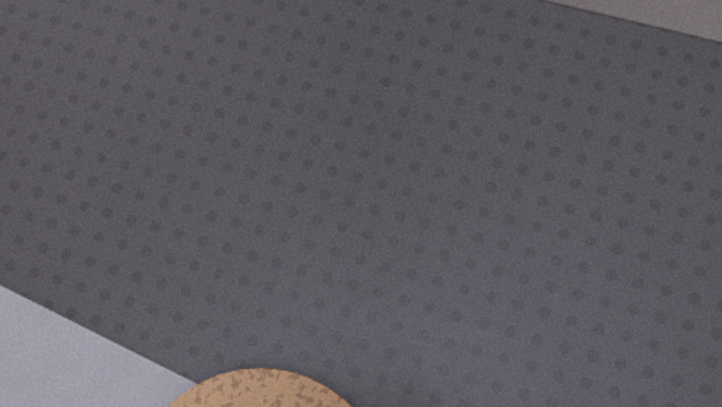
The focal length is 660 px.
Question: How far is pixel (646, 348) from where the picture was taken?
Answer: 24.8 centimetres.

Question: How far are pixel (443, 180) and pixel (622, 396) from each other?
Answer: 10.5 centimetres.

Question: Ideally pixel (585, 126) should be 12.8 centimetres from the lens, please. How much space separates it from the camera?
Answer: 26.4 centimetres.

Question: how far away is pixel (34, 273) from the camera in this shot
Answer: 26.5 centimetres.

